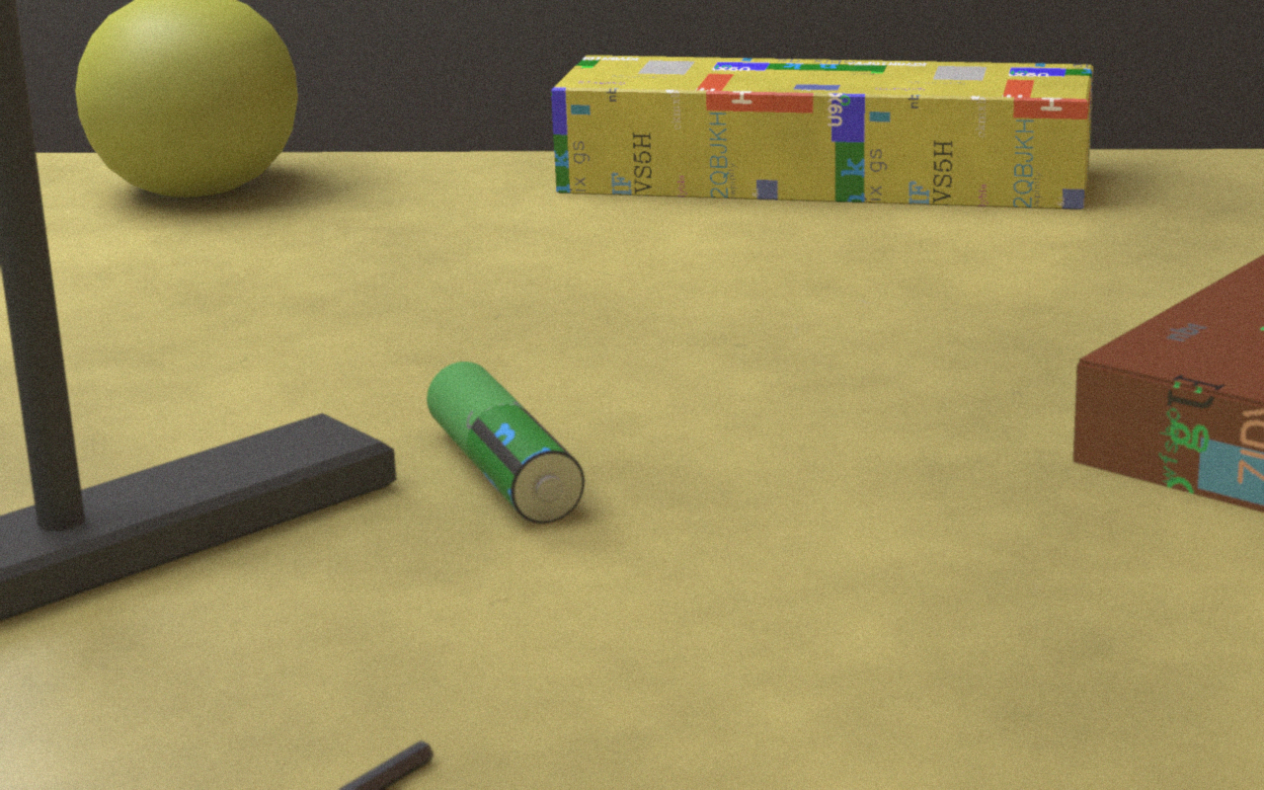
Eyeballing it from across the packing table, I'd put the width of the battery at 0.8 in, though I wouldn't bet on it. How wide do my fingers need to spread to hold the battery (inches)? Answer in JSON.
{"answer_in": 0.7}
